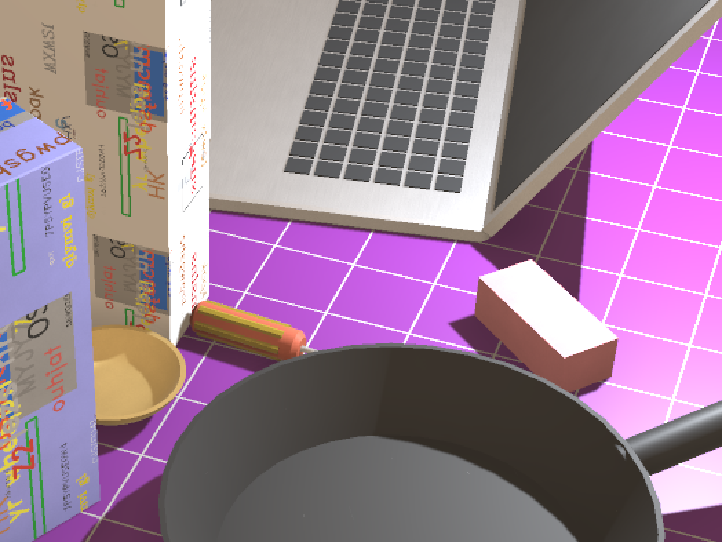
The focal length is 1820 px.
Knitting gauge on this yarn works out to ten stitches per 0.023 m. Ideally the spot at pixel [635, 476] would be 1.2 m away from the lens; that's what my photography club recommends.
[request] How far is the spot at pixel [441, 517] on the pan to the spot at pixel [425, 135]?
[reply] about 0.34 m
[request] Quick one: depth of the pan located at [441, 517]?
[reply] about 0.921 m
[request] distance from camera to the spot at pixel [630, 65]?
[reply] about 1.055 m
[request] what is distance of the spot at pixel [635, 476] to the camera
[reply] about 0.899 m
